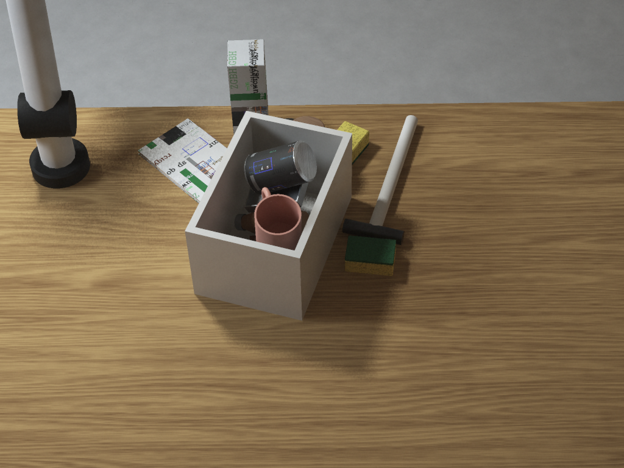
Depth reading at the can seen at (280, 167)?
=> 204 centimetres
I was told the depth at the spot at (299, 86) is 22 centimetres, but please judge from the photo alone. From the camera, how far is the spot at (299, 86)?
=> 334 centimetres
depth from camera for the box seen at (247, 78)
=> 220 centimetres
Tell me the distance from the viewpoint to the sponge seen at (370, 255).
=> 209 centimetres
